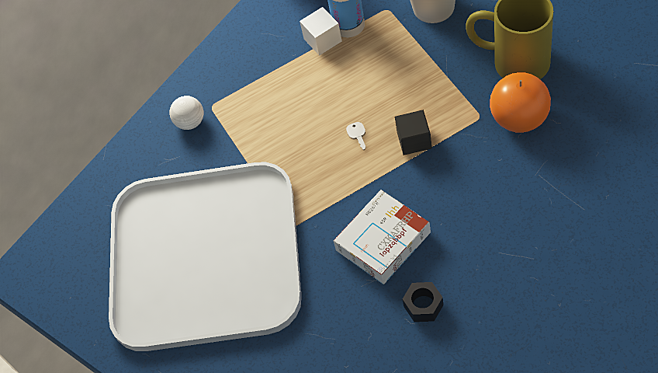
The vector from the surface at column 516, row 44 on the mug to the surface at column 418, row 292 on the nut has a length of 12.7in.
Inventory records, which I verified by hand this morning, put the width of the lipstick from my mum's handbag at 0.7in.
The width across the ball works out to 1.6in.
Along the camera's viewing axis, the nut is 47.2in out.
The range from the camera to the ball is 52.9in.
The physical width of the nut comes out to 1.7in.
